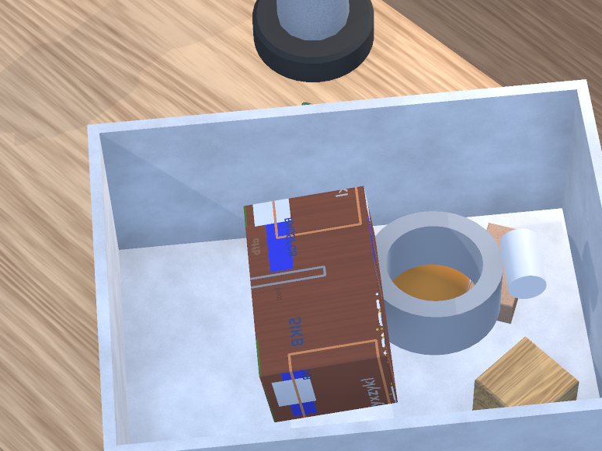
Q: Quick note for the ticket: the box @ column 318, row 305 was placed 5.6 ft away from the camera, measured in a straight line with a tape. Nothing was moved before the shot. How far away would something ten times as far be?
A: 56 ft
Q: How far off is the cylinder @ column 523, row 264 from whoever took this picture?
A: around 5.8 ft
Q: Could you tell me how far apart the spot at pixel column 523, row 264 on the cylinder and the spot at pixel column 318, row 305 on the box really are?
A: around 0.6 ft
